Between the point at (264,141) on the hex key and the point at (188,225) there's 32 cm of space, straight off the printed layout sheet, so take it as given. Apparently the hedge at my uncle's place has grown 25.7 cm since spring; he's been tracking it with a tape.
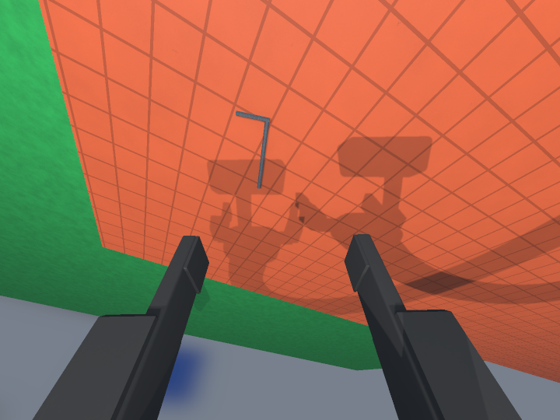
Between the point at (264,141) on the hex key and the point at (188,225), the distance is 32 cm.
